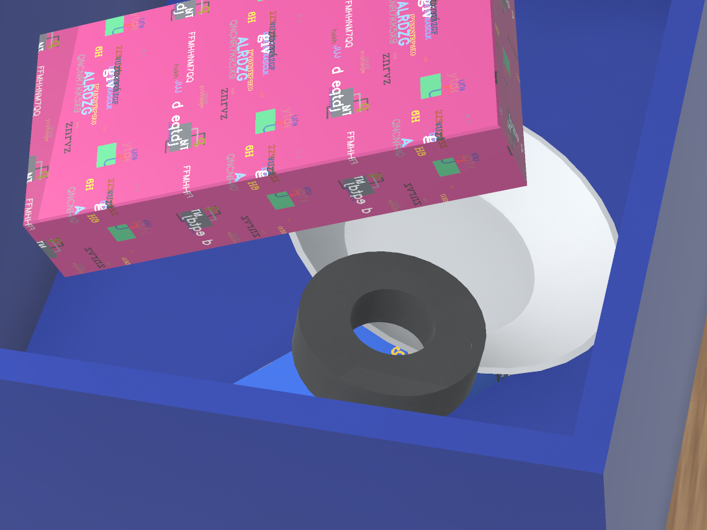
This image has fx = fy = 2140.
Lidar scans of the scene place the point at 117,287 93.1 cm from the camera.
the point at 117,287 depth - 93.1 cm.
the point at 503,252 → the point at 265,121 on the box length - 17.1 cm.
